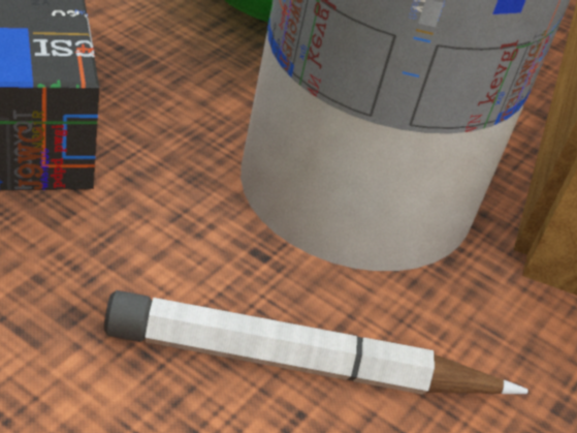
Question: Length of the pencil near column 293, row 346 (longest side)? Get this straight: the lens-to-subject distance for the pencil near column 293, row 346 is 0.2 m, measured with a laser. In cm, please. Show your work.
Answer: Depth: about 20.0 cm (as stated)
Edge pixels: (105, 311), (526, 392)
Apparent span = sqrt((526 - 105)^2 + (392 - 311)^2) = 429 px
Focal length: about 980 px
Real span = depth * apparent span / focal length = 20.0 * 429 / 980 = 8.8 cm
